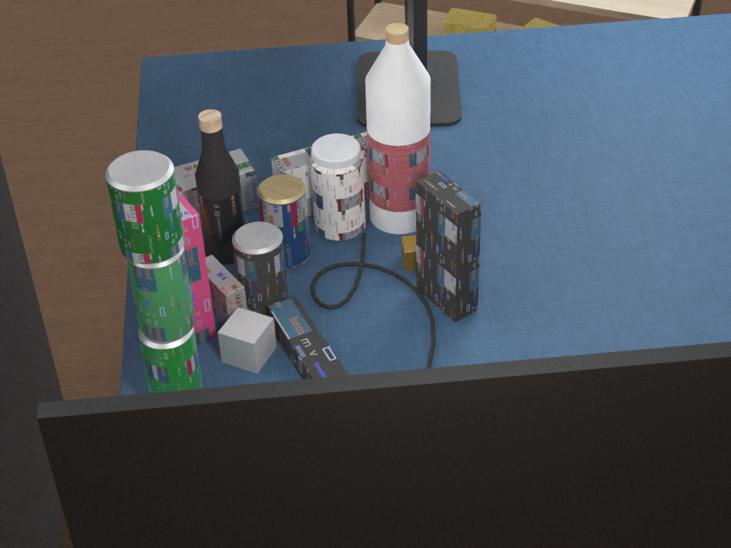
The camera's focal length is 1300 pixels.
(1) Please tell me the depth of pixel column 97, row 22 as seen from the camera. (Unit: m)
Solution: 4.22
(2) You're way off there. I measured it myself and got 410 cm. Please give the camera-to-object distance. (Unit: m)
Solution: 4.1
